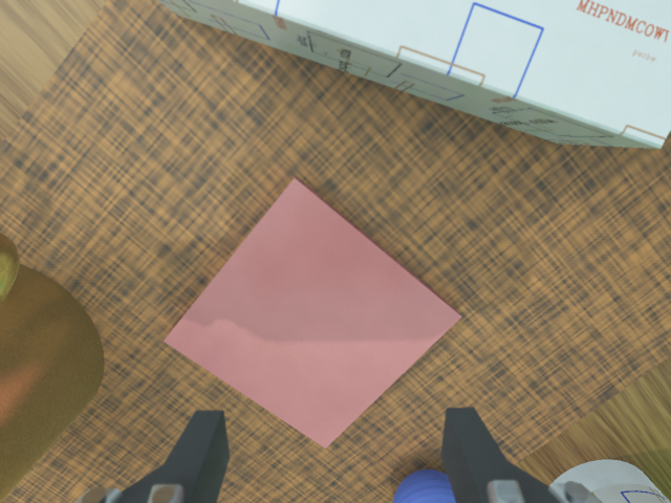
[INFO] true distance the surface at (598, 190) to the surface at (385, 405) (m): 0.138
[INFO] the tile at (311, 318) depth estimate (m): 0.171
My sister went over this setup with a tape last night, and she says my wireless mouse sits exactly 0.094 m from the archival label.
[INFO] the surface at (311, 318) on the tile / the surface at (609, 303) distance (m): 0.139
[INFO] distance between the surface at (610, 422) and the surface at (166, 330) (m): 0.23
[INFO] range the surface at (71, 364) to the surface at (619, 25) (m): 0.22
